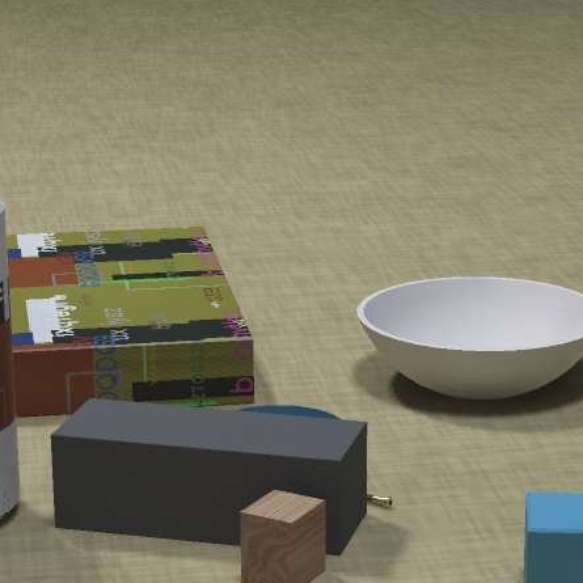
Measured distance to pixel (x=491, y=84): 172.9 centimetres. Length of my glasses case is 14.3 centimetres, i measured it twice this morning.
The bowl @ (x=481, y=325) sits 108.4 centimetres from the camera.
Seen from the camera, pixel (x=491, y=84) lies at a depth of 172.9 centimetres.
